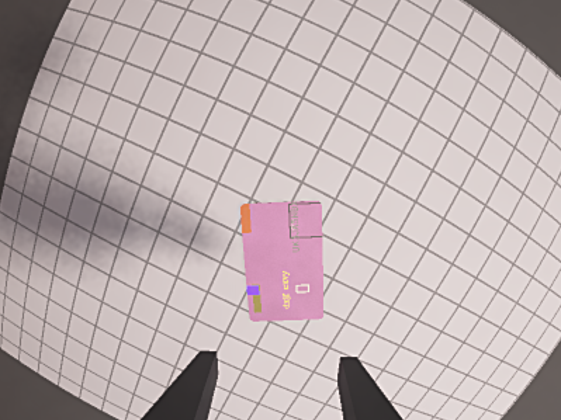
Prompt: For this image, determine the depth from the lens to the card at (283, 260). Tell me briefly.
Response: 25.1 centimetres.

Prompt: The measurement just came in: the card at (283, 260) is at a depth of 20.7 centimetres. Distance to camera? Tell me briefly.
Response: That's 20.7 centimetres.

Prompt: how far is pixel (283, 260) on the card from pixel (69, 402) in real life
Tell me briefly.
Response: 21.3 centimetres

